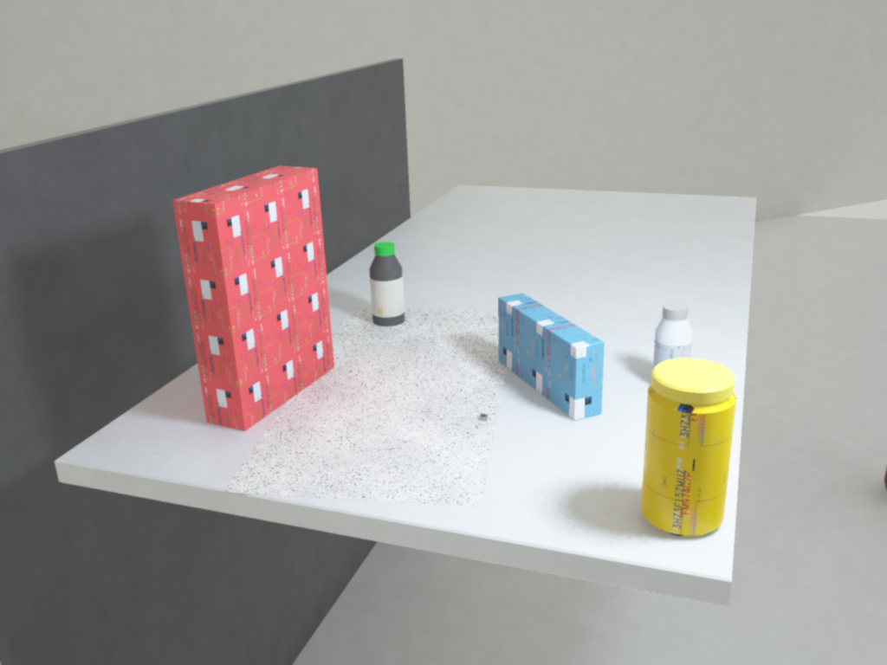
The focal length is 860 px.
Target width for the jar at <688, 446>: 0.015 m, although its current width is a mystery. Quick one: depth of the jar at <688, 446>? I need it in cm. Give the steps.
Real span ≈ 7.3 cm
Edges: (645, 443), (730, 451)
Span in pixels = √((730 - 645)² + (451 - 443)²) = 85 px
Distance from the camera = focal length · real span / span in pixels = 860 · 7.3 / 85 = 73.9 cm
